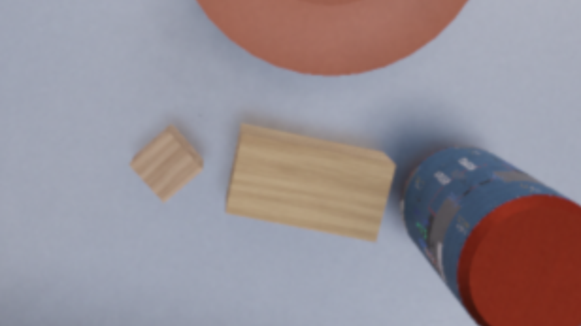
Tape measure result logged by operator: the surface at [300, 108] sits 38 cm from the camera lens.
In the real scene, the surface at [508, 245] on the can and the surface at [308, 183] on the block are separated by 9.6 cm, point to point.
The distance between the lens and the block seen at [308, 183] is 35.6 cm.
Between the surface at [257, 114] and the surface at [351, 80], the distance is 4.5 cm.
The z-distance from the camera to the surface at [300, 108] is 38 cm.
